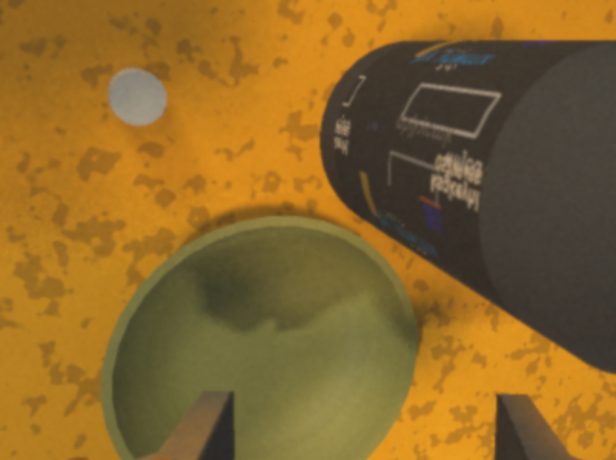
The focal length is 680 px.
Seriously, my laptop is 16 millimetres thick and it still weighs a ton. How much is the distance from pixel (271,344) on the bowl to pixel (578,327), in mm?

131 mm

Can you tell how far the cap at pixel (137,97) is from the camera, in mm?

183 mm

